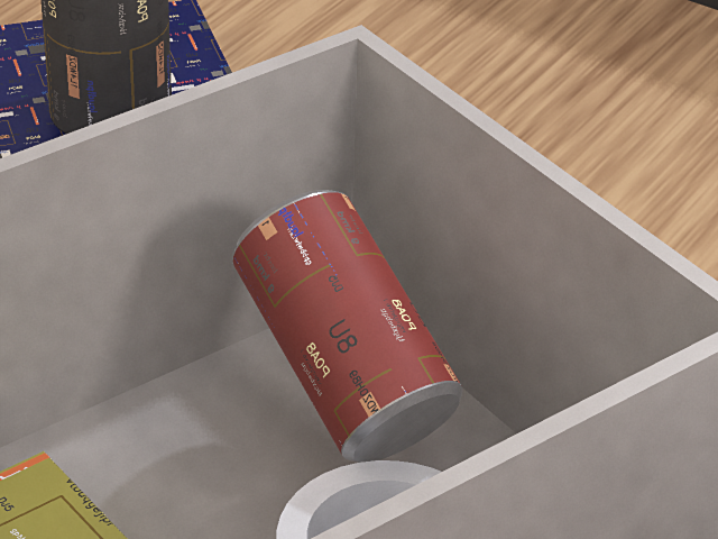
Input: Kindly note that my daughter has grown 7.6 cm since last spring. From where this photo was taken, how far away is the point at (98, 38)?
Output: around 123.7 cm
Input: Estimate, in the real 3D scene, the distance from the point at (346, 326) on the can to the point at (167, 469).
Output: around 14.4 cm
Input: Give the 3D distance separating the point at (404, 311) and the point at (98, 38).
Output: around 30.9 cm
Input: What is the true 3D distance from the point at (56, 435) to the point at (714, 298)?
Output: around 36.2 cm
